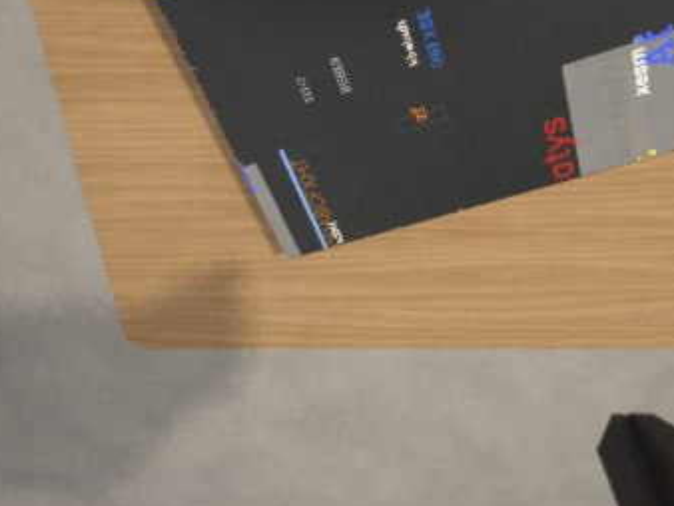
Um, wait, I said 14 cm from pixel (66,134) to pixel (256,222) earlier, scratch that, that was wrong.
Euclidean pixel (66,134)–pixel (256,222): 8 cm
